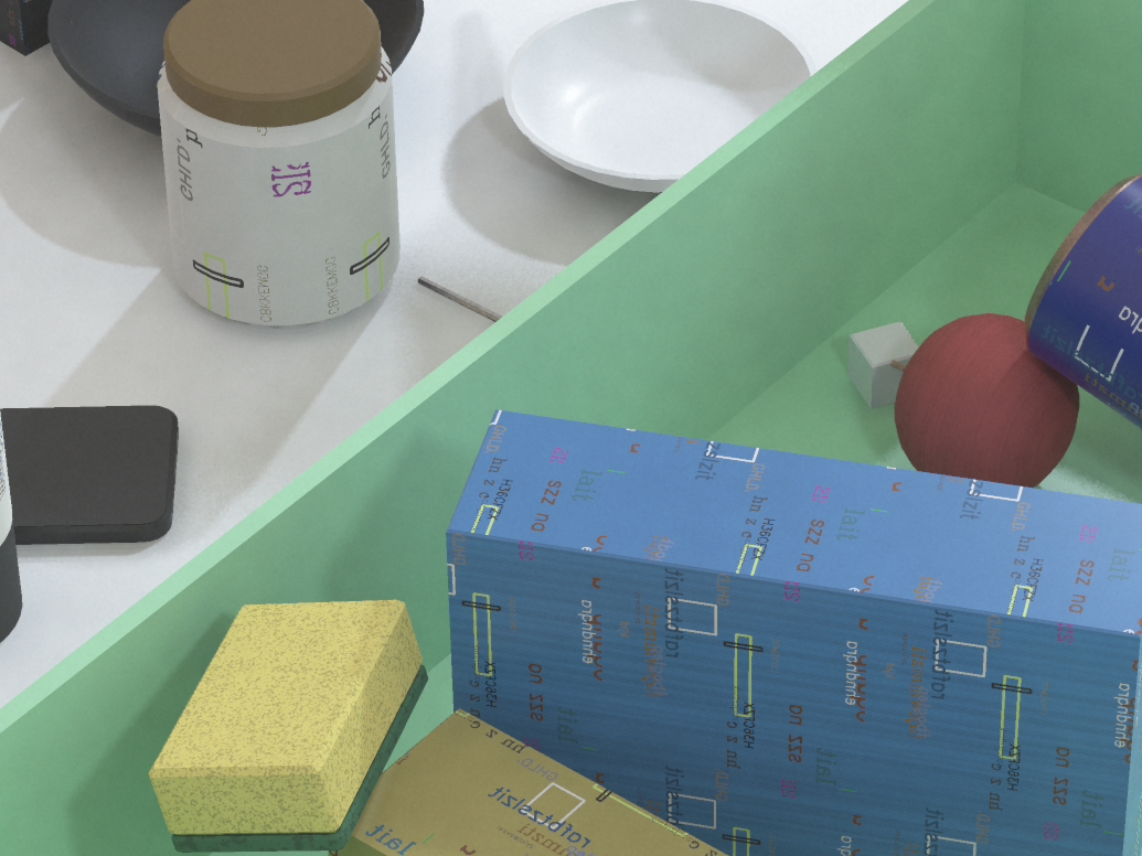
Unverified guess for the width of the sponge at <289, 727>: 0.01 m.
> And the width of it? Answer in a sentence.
I'd estimate 0.06 m.
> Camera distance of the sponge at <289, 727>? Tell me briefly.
Somewhere near 1.43 m.
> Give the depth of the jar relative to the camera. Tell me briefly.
Approximately 1.72 m.
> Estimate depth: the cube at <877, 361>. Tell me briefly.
Depth: 1.72 m.
